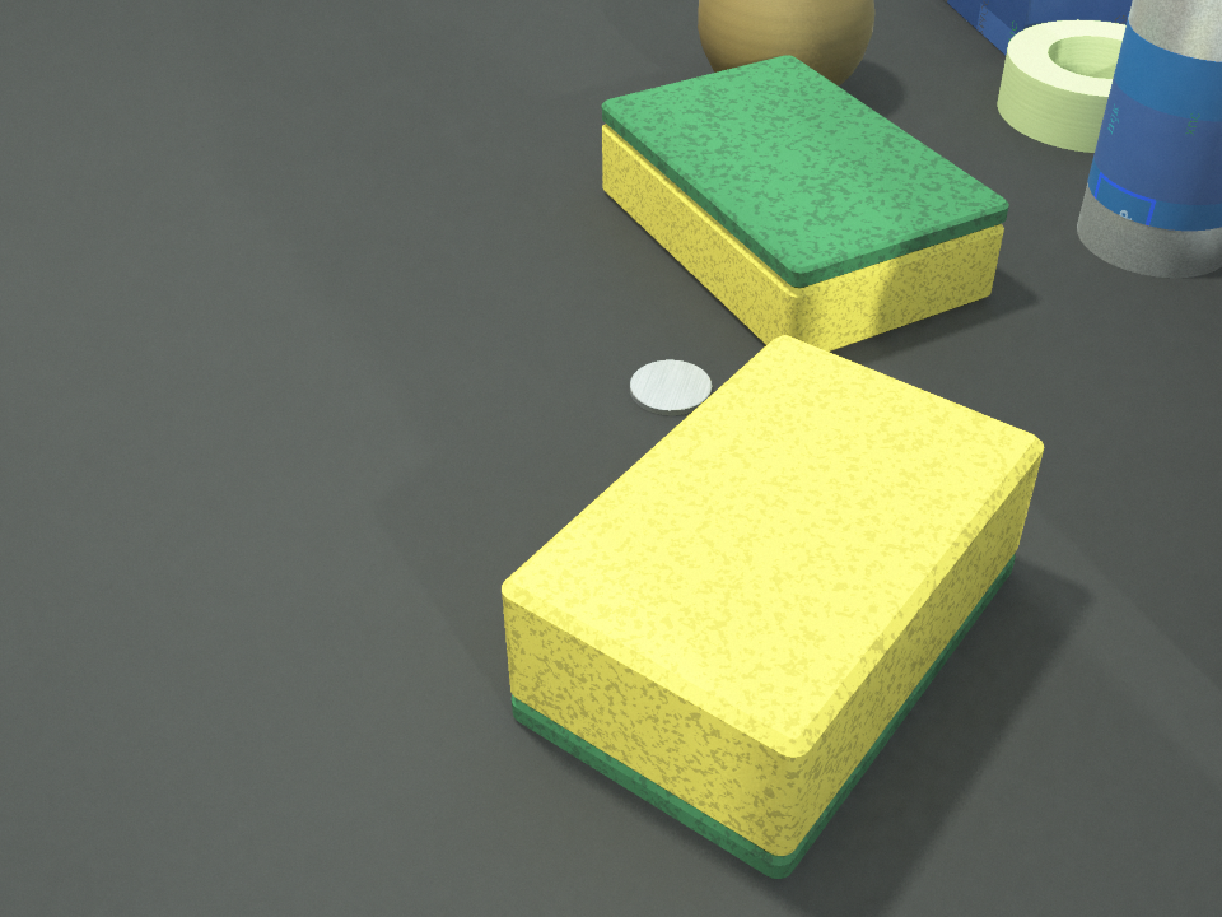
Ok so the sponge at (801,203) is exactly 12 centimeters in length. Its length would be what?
It's 12 centimeters, as stated.
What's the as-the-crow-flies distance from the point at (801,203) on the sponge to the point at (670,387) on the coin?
6.4 centimeters
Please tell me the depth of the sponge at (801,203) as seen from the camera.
The camera is 37.1 centimeters from the sponge at (801,203).
